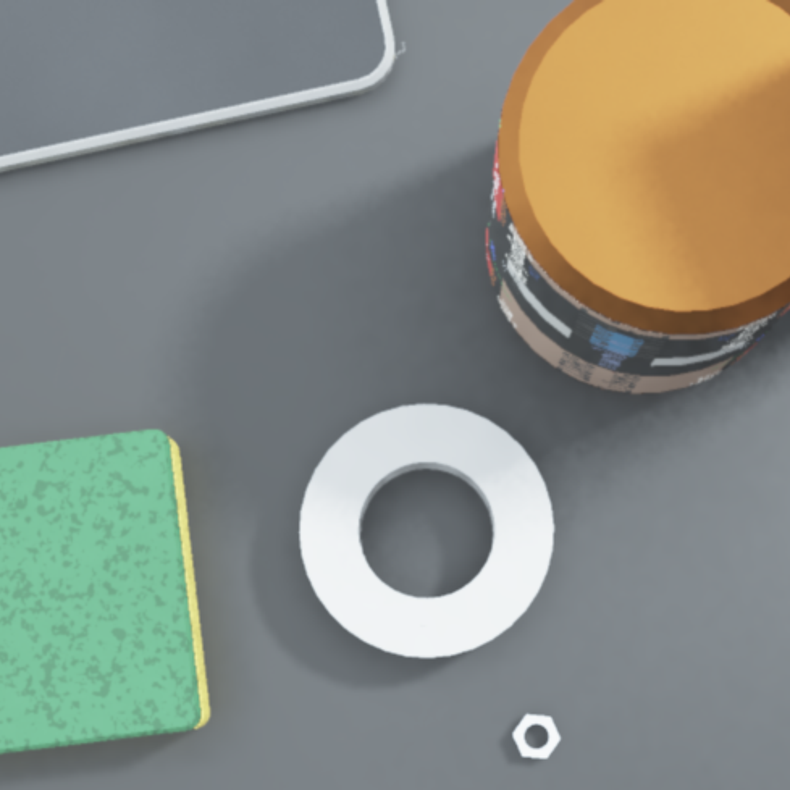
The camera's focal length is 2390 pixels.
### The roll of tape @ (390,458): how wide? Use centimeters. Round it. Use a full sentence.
For the roll of tape @ (390,458), the width is 6cm.

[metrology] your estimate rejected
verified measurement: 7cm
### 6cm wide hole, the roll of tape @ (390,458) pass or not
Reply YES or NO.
NO

